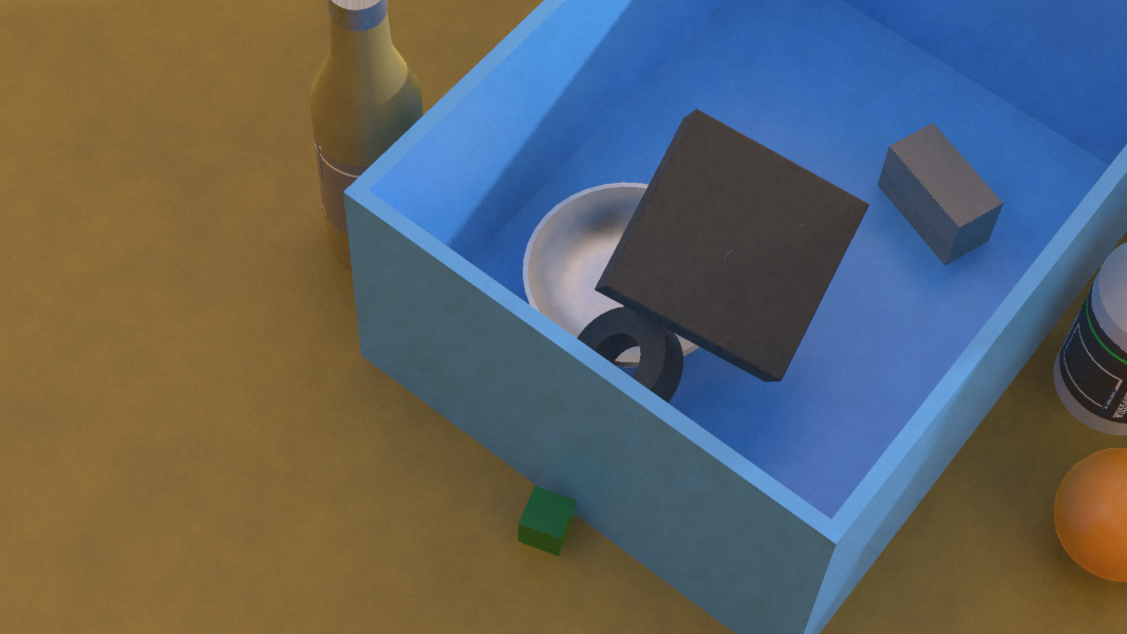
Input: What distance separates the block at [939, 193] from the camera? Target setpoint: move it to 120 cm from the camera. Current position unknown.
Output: 118 cm
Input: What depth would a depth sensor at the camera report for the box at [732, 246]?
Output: 106 cm
